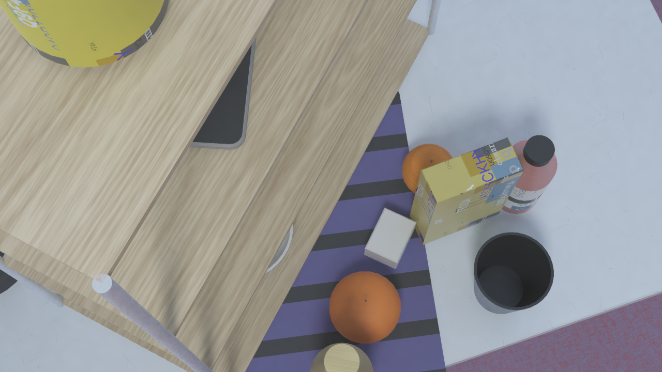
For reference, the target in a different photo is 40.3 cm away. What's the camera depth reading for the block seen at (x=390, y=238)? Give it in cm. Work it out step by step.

Physical size ≈ 5.6 cm
Opposite edges: (379, 261), (400, 215)
Size in pixels = sqrt((400 - 379)^2 + (261 - 215)^2) = 51 px
Focal length ≈ 910 px
Distance from the camera = focal length * physical size / size in pixels = 910 * 5.6 / 51 = 99.9 cm
